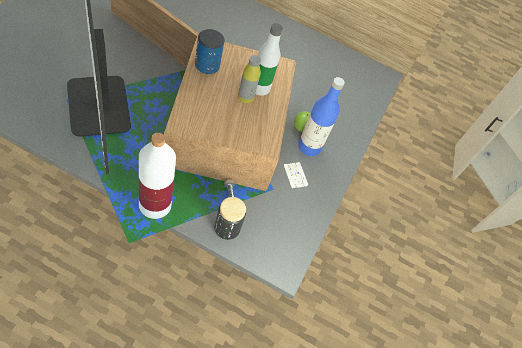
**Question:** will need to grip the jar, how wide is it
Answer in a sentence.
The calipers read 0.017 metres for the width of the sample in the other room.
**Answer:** Measured across, the jar comes to 0.07 metres.

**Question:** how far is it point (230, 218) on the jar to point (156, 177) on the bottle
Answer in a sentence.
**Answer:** Measured point to point, point (230, 218) on the jar and point (156, 177) on the bottle are 0.22 metres apart.

